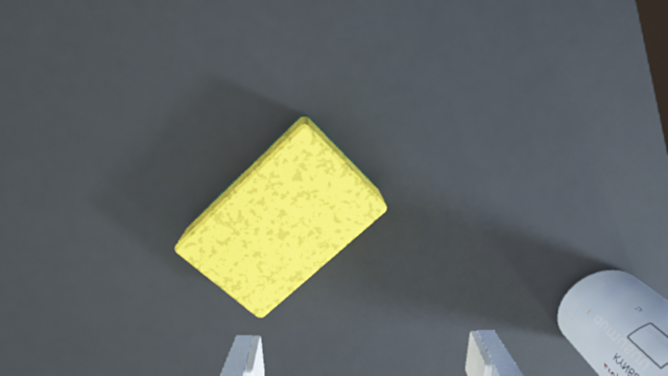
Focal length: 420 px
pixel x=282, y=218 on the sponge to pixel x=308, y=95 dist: 8 cm
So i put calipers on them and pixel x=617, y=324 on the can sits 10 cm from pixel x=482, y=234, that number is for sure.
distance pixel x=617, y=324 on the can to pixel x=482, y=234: 10 cm
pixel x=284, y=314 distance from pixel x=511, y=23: 25 cm
